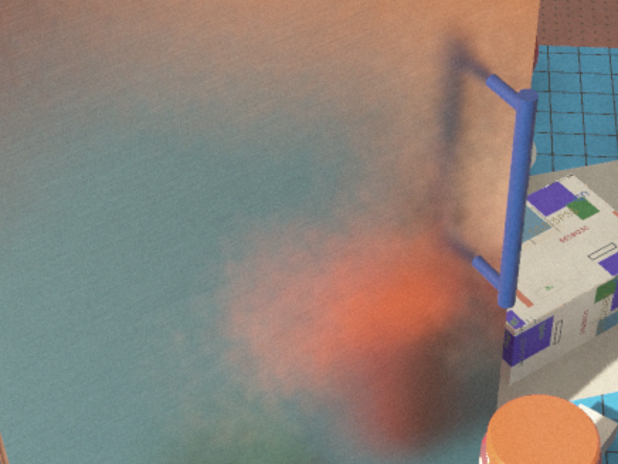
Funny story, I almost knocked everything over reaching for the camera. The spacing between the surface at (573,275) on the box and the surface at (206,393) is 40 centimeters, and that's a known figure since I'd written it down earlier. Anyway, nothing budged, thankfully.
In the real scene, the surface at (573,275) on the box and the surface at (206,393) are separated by 40 centimeters, point to point.
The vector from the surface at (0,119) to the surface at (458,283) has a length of 36 centimeters.
